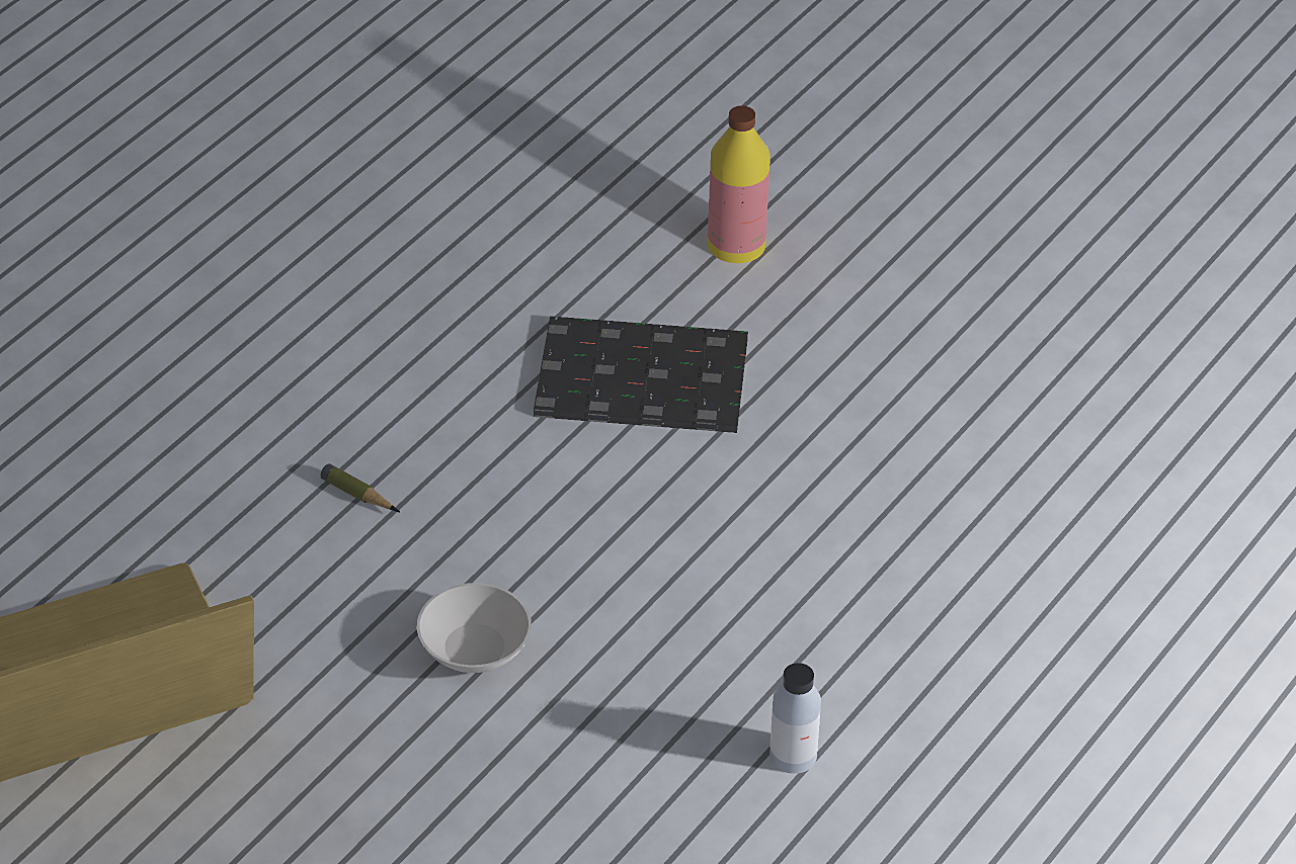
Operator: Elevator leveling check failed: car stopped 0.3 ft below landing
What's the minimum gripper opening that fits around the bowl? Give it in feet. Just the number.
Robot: 0.4
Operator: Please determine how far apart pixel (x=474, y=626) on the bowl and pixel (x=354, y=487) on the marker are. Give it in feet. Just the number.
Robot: 0.8
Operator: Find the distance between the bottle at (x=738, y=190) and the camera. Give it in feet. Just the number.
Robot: 12.8
